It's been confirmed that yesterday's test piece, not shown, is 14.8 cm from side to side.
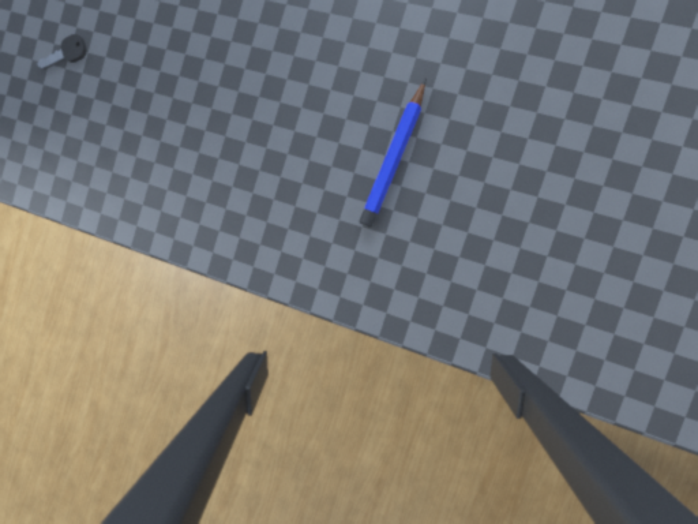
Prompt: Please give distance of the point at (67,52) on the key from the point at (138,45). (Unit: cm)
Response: about 5.9 cm

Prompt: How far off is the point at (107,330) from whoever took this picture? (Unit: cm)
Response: about 130.4 cm

